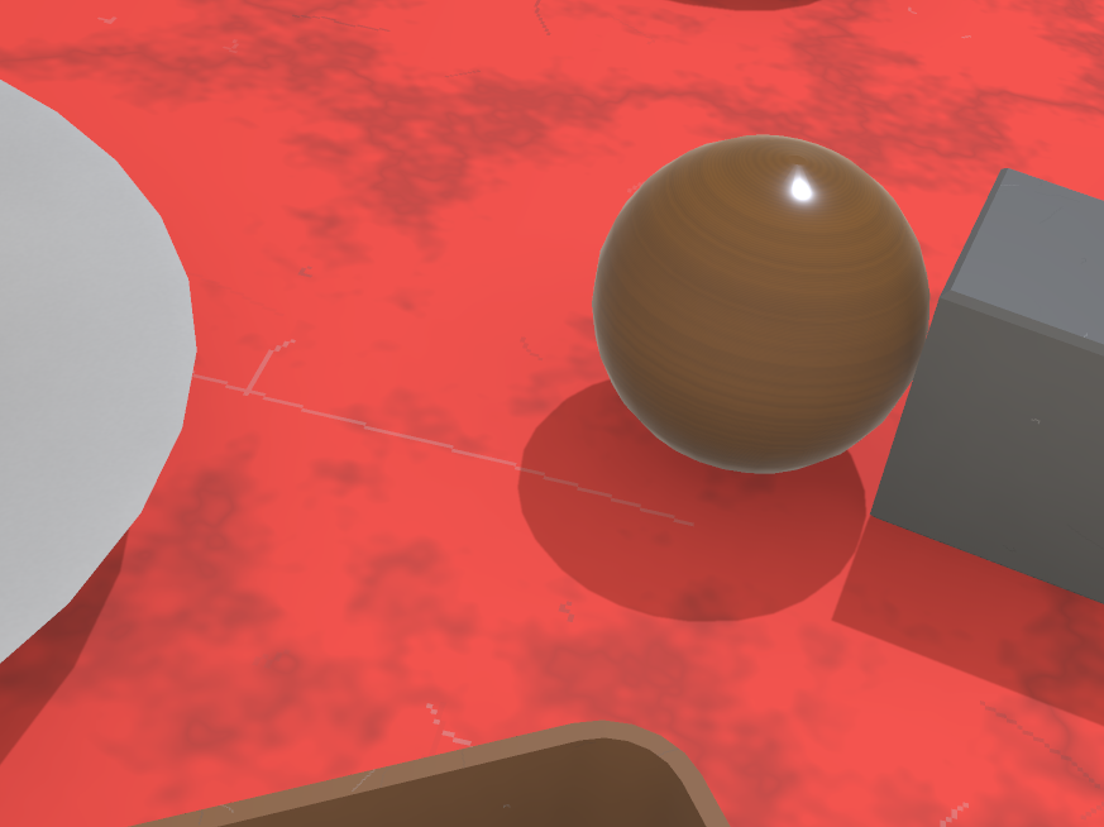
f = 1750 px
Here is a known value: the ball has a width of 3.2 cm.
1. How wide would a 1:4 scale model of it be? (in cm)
0.8 cm.
